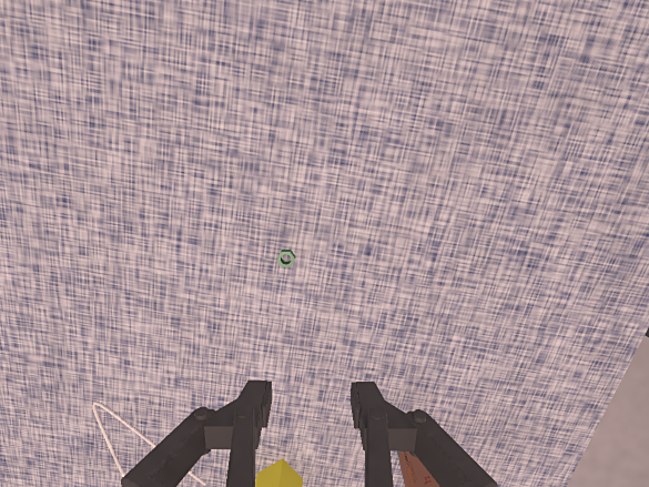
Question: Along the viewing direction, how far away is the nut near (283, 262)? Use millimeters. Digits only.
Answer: 257

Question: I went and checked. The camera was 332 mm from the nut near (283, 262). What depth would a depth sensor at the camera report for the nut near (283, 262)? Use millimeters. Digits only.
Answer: 332

